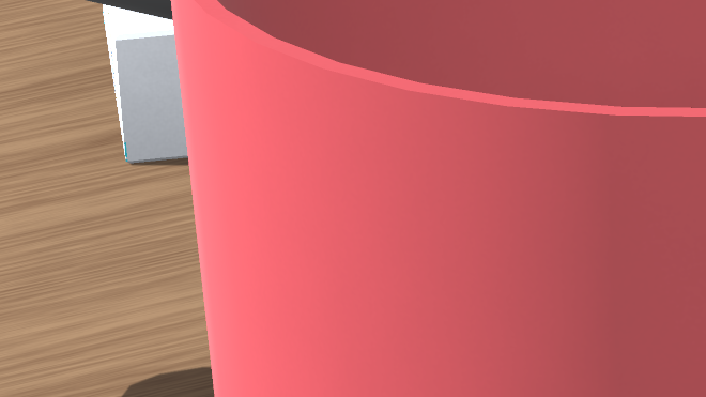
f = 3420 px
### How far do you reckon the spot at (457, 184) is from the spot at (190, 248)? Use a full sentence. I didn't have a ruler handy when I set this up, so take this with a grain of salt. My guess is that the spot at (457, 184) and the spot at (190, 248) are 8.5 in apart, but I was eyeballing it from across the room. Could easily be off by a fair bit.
The distance from the spot at (457, 184) to the spot at (190, 248) is 7.7 in.

